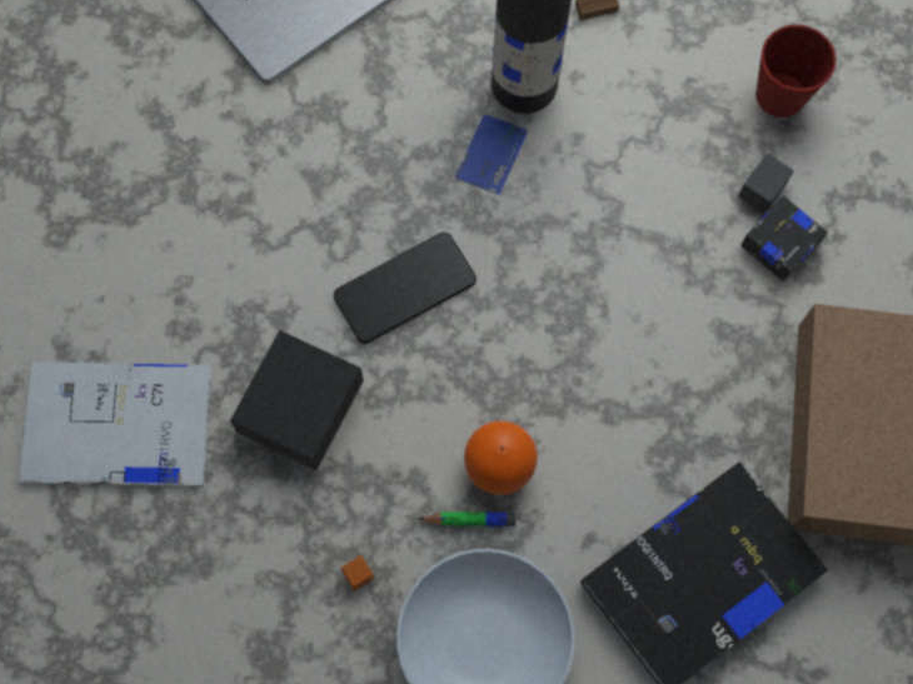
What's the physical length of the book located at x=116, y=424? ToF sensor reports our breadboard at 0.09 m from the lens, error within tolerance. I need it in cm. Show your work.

Distance ≈ 142.9 cm
Edges: (25, 422), (206, 425)
Span in pixels = √((206 − 25)² + (425 − 422)²) = 181 px
Focal length ≈ 1370 px
Actual span = distance × span in pixels ÷ focal length = 142.9 × 181 ÷ 1370 = 18.9 cm
